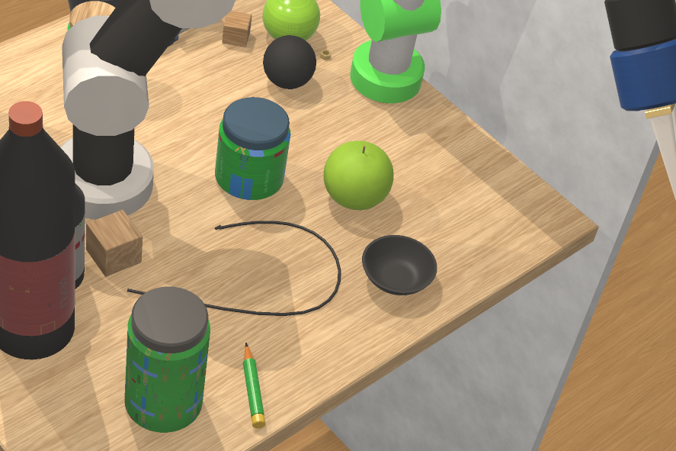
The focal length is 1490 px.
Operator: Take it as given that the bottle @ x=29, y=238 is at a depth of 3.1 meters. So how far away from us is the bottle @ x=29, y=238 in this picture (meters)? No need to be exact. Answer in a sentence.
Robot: Relative to the camera, the bottle @ x=29, y=238 sits at a depth of 3.1 meters.
